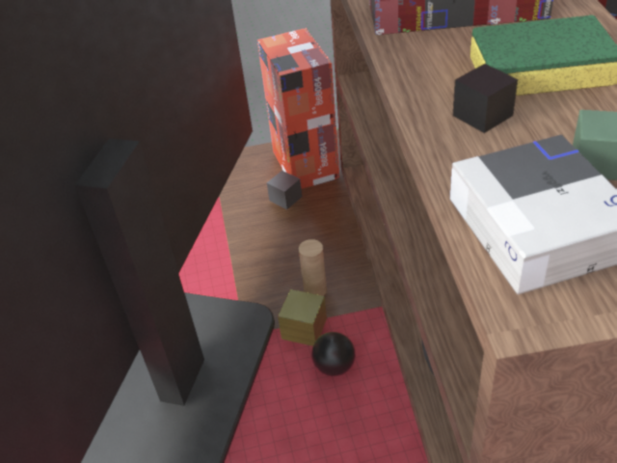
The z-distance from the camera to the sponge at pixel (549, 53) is 53 centimetres.
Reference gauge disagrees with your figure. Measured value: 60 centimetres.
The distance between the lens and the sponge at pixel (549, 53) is 60 centimetres.
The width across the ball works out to 4.7 centimetres.
